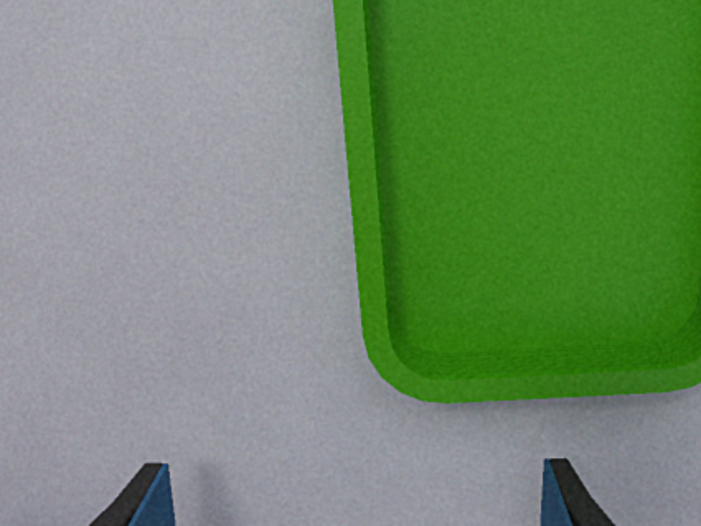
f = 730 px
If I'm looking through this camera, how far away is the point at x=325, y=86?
17 cm
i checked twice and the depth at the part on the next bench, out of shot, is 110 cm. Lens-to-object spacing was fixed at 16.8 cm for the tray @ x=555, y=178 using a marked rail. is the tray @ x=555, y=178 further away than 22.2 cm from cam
No
